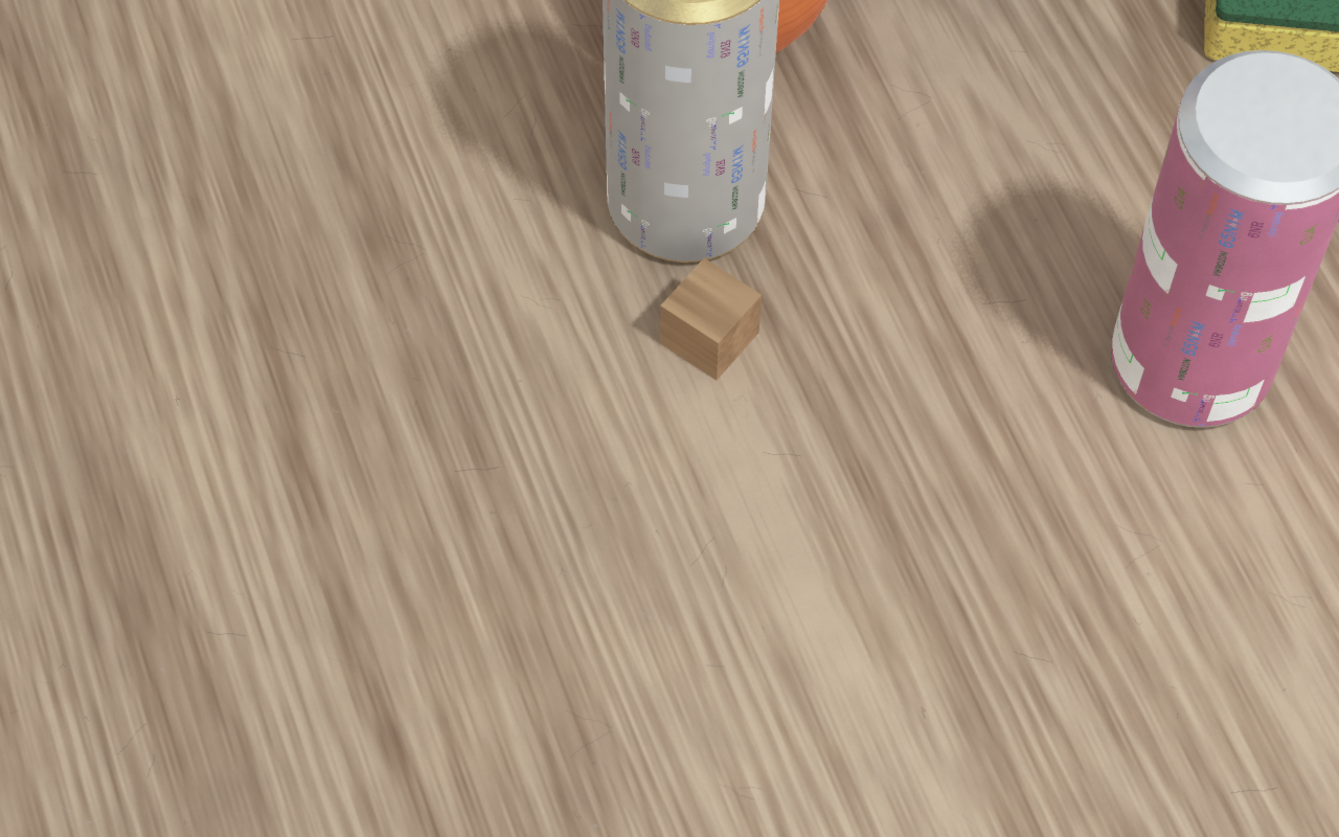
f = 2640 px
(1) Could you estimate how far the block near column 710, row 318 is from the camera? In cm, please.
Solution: 83.7 cm
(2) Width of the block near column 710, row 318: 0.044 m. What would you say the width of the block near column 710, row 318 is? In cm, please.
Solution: 4.4 cm
